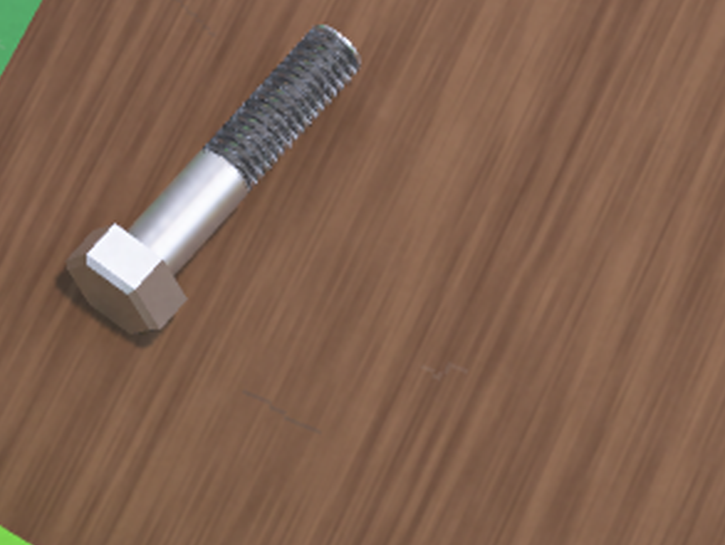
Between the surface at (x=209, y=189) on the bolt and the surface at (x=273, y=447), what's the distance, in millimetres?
23 millimeters.
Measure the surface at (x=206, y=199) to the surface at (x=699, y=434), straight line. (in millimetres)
48 millimeters.
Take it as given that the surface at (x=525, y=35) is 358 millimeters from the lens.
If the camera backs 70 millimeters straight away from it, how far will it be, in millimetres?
428 millimeters.
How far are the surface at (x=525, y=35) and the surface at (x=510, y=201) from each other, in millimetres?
17 millimeters.
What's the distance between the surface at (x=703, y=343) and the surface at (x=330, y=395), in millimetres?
34 millimeters.
